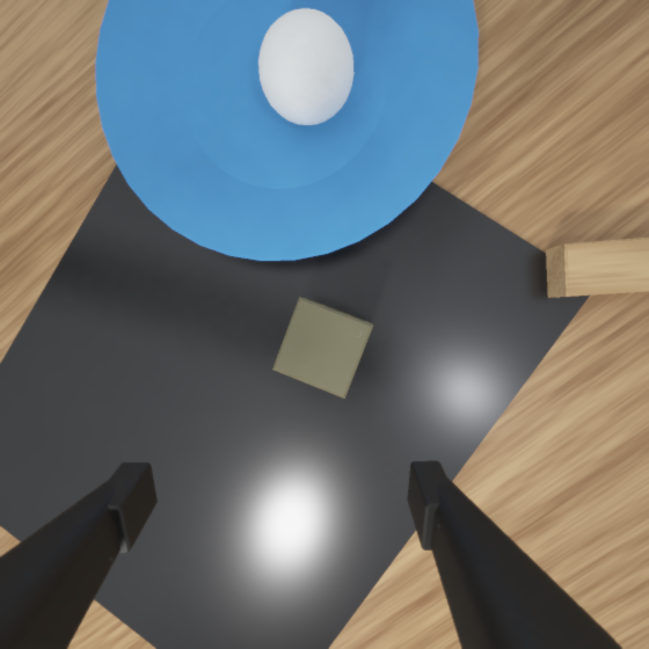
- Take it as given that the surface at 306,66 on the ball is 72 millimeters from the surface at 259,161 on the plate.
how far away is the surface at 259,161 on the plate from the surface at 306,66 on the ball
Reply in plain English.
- 72 millimeters
